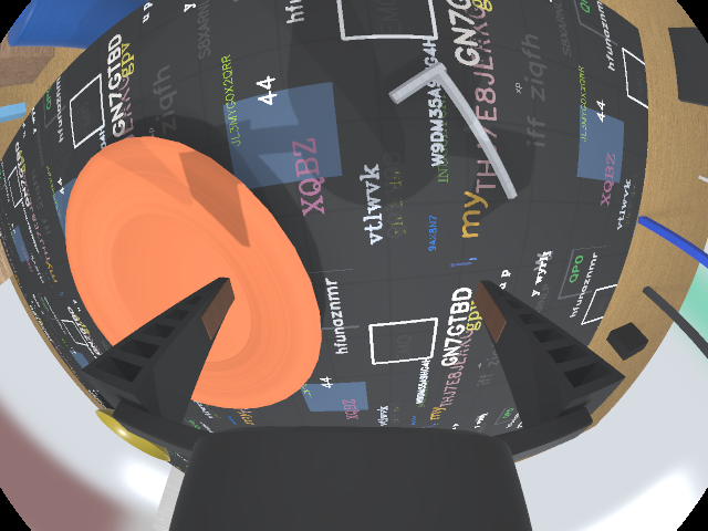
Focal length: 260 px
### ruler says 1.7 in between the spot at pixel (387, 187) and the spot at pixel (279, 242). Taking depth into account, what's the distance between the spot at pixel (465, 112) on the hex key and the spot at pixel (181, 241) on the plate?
about 4.9 in

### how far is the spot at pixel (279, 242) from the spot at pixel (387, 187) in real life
1.7 in

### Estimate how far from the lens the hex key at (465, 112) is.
about 2.9 in

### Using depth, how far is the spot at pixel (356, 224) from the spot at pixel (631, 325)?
about 88.4 in

